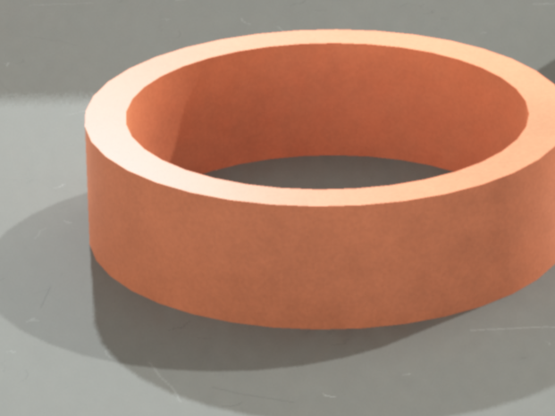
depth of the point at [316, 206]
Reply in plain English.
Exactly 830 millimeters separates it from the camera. 830 millimeters from the camera.
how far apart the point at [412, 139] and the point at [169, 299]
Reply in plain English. 108 millimeters
